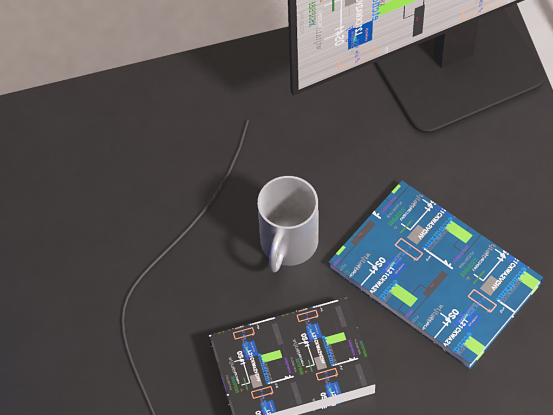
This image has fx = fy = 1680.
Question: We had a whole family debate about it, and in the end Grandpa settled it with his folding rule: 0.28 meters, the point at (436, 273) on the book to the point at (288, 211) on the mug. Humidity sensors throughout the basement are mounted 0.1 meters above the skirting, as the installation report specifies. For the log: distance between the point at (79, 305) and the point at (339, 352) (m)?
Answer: about 0.45 meters

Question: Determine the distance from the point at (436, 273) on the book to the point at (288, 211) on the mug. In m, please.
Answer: 0.28 meters

